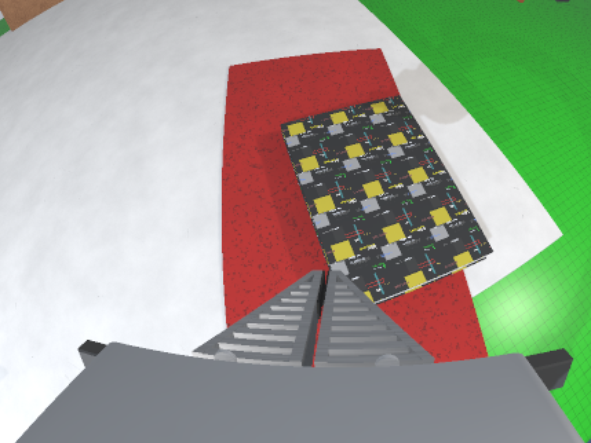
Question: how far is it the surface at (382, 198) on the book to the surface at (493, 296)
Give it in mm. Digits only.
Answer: 807

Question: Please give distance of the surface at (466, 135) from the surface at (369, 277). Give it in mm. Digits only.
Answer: 250

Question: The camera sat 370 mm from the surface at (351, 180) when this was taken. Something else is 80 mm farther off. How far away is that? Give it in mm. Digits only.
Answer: 450

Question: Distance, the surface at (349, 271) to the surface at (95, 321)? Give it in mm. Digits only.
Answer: 303

